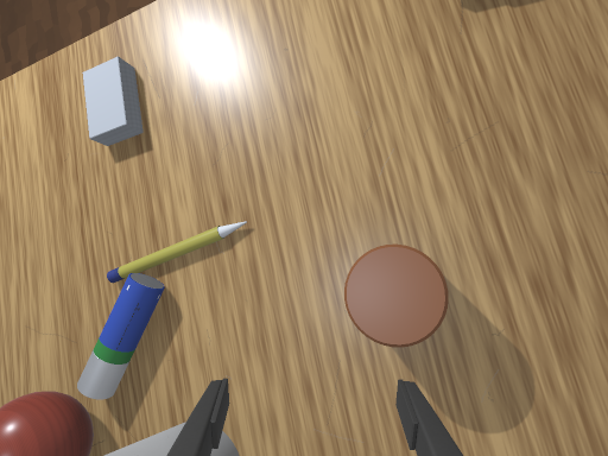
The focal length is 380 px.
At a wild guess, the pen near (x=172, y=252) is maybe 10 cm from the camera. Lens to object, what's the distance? Approximately 22.2 cm
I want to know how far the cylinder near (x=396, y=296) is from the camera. Approximately 15.3 cm
